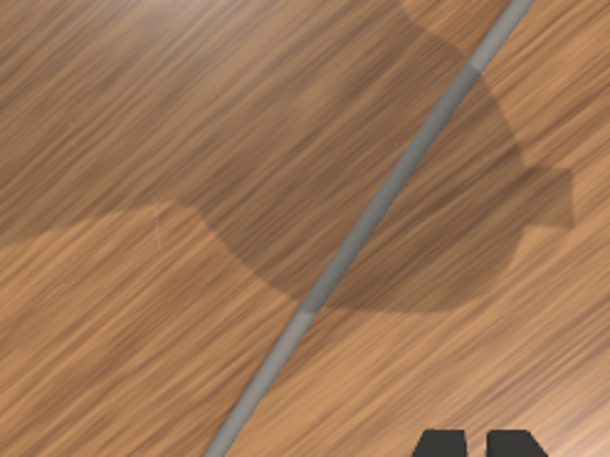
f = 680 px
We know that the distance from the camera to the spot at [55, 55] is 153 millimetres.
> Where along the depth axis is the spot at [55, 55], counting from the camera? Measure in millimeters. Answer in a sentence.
The distance between the lens and the spot at [55, 55] is 153 millimetres.
